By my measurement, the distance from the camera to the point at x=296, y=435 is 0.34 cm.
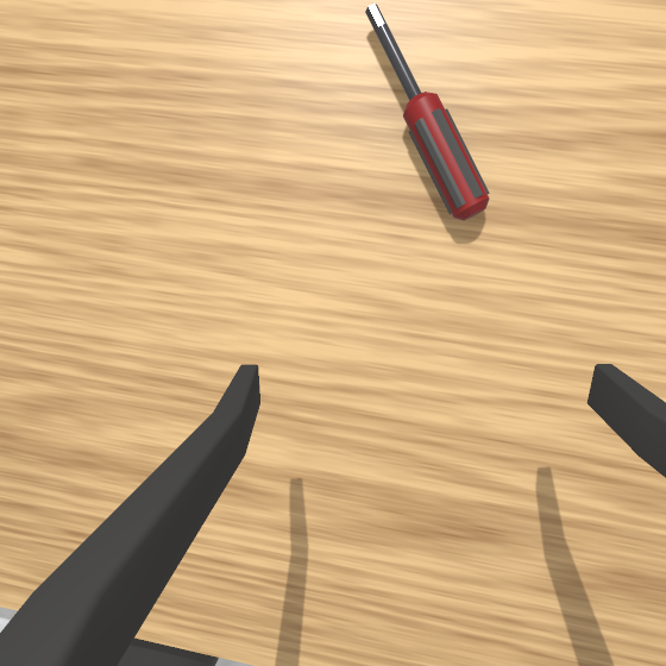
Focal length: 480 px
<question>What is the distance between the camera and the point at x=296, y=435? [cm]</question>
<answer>0.34 cm can't be right. It looks like about 22.5 cm.</answer>
